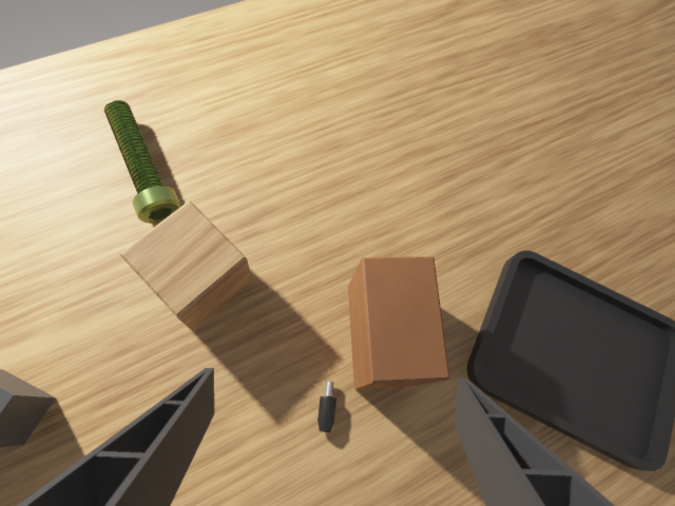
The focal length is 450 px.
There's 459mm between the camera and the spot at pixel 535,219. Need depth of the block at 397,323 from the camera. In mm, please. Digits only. 321
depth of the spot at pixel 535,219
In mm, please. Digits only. 459
